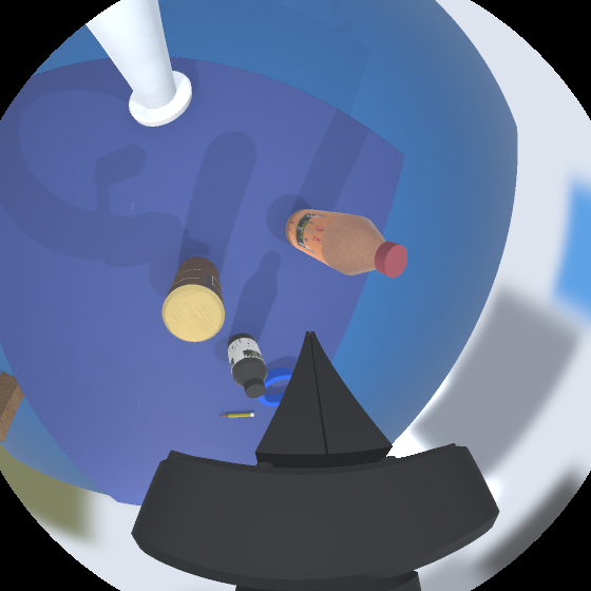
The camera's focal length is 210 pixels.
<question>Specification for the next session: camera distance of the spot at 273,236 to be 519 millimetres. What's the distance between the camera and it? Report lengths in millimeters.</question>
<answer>317</answer>
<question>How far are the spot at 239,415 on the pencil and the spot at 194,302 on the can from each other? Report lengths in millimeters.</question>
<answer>375</answer>
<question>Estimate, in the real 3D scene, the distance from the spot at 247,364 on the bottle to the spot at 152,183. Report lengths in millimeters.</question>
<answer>292</answer>
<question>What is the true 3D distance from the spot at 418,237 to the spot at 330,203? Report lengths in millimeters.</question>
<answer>1543</answer>
